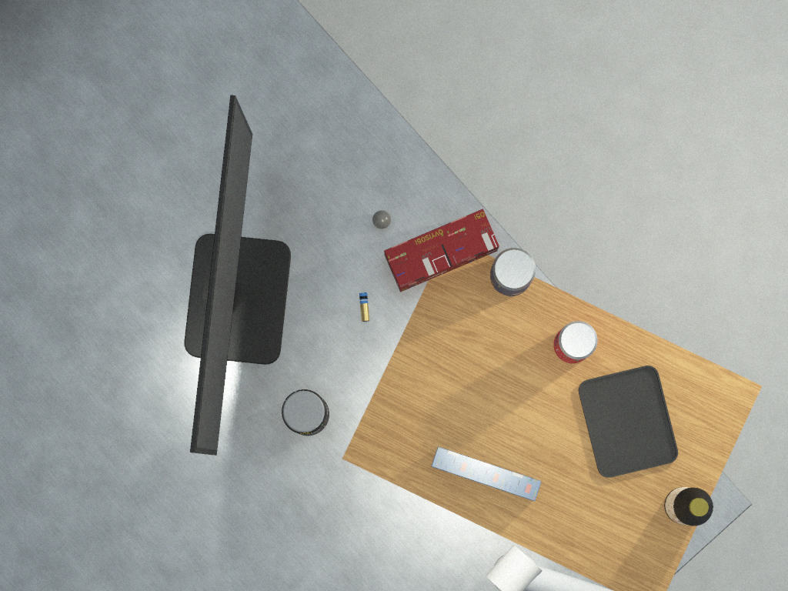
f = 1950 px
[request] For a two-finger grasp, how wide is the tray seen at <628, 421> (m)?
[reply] ~0.14 m
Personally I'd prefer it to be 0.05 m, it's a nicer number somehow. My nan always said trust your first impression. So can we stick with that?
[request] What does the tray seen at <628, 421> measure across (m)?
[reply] ~0.14 m
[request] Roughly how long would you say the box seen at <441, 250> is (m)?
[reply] ~0.19 m
